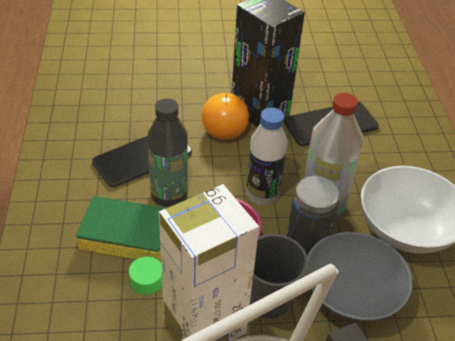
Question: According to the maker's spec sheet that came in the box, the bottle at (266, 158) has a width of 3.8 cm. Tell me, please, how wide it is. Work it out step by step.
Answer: Physical size = 3.8 cm (your figure)
Answer: 3.8 cm
